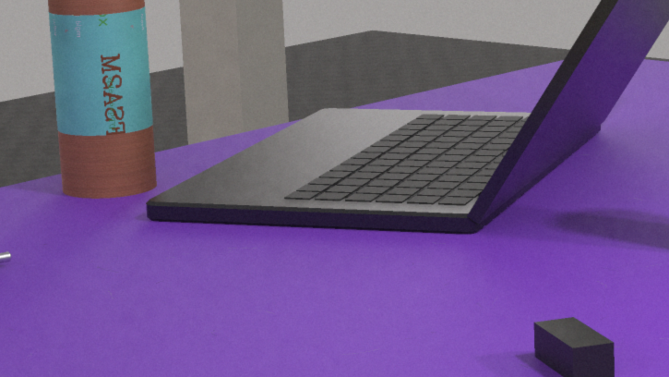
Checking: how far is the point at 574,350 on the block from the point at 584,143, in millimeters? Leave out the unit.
520
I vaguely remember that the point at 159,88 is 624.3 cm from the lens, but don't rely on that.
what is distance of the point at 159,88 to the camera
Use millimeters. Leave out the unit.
6472
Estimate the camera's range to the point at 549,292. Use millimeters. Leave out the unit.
1078
